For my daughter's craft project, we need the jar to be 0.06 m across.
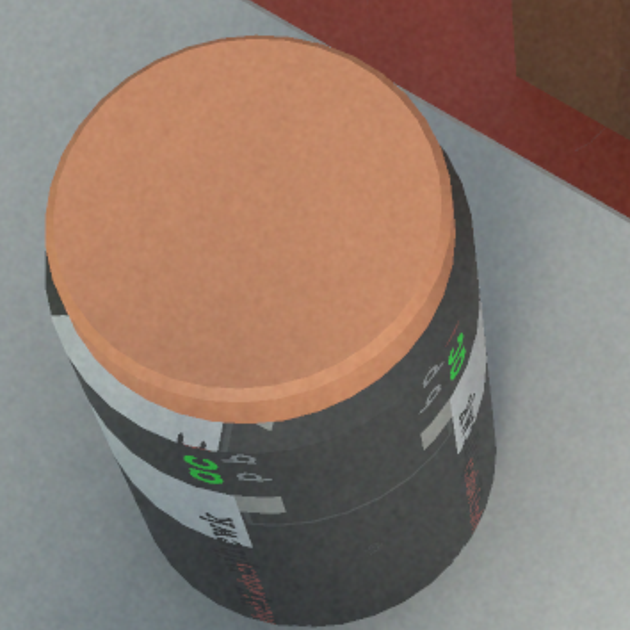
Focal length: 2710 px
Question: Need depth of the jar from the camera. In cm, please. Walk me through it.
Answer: True size ~ 8.3 cm
Endpoints: (97, 416), (473, 240)
Size in the image = sqrt((473 - 97)**2 + (416 - 240)**2) = 415 px
Distance from the camera = focal length * true size / size in the image = 2710 * 8.3 / 415 = 54.2 cm
